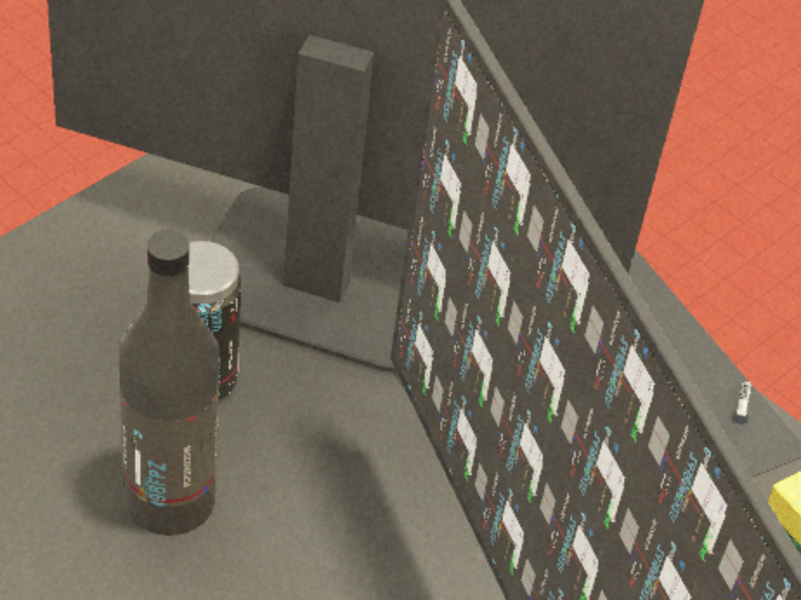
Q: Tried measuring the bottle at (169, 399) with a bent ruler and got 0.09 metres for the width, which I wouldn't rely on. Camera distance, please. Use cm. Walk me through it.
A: Actual span: about 7.3 cm
Endpoints: (120, 382), (217, 382)
Span in the image = 217 - 120 = 97 px
Focal length: about 1820 px
Distance = focal length * actual span / span in the image = 1820 * 7.3 / 97 = 137.0 cm
